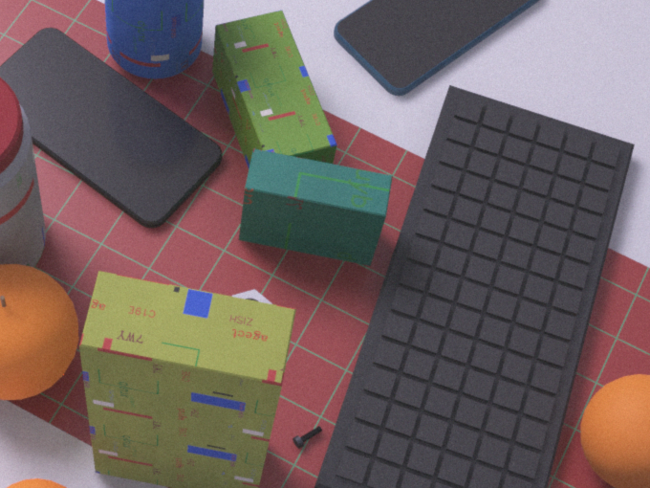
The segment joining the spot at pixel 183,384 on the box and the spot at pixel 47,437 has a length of 189 millimetres.
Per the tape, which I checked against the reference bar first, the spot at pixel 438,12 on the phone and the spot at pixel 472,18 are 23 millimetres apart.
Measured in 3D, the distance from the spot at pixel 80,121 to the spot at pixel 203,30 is 109 millimetres.
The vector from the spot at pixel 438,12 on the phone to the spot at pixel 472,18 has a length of 23 millimetres.
